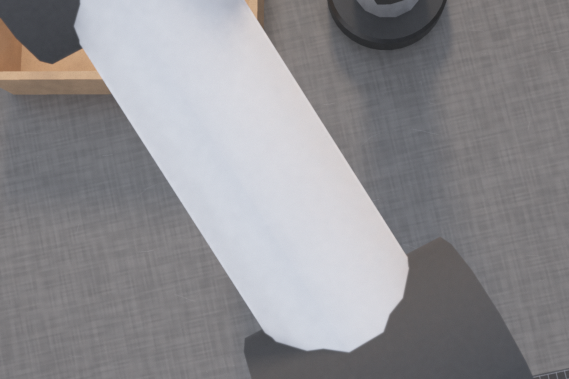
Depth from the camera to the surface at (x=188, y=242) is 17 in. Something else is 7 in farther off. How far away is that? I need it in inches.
24 in.
